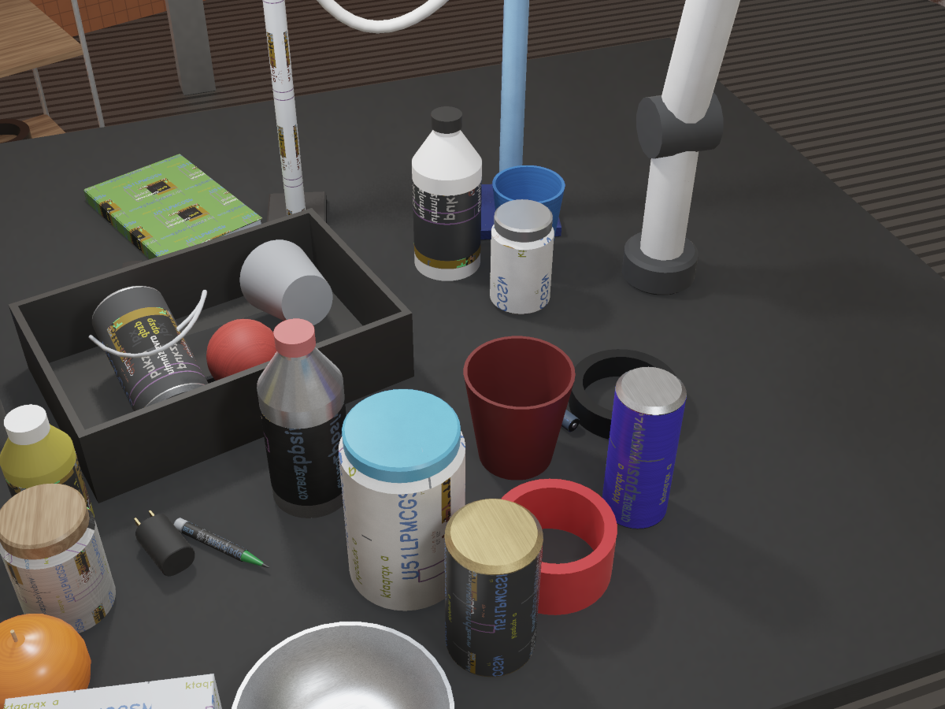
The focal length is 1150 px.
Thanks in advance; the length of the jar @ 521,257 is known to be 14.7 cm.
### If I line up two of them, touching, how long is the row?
29.4 cm

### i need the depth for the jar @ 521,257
142.1 cm

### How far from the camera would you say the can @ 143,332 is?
128.1 cm

